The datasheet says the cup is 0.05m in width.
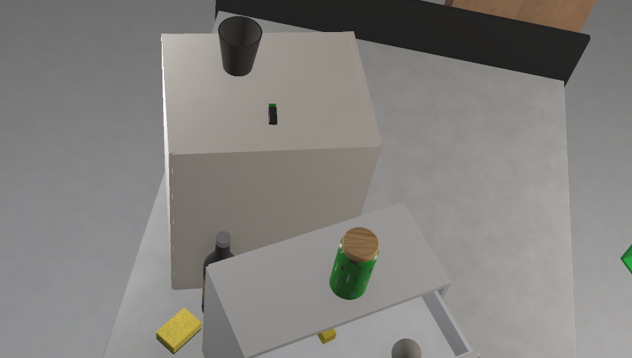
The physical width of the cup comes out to 0.05m.
